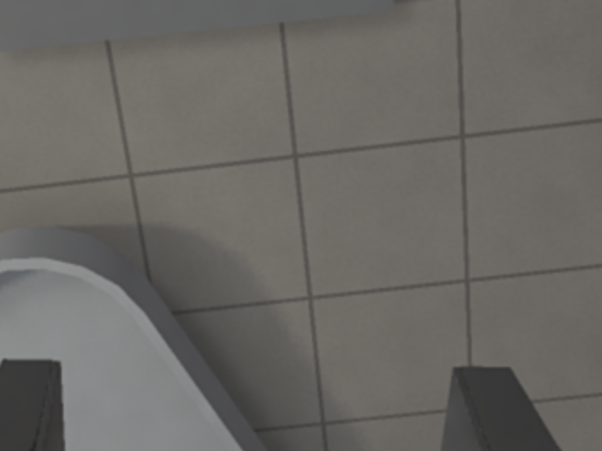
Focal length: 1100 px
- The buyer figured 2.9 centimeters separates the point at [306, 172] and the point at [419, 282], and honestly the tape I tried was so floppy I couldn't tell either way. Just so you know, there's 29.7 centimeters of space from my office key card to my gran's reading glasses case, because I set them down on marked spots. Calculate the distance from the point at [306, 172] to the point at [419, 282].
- about 3.7 centimeters
